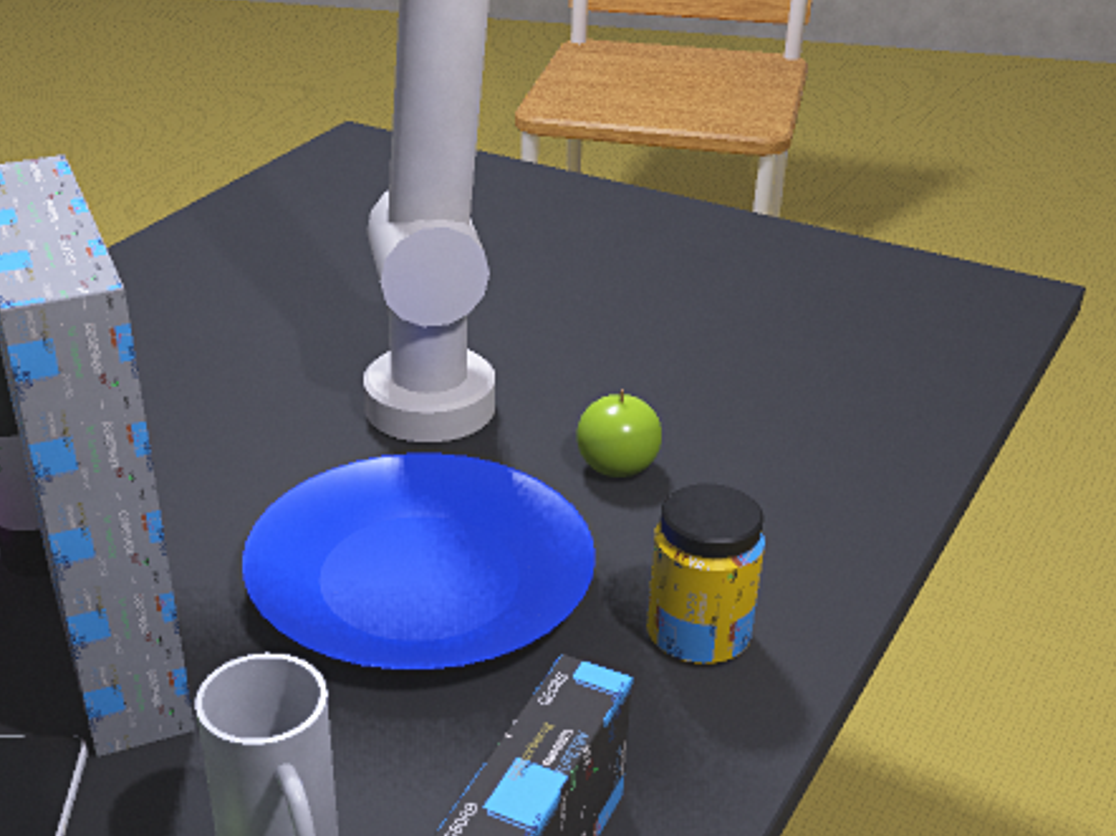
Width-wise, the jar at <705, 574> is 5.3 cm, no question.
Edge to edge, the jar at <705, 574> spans 5.3 cm.
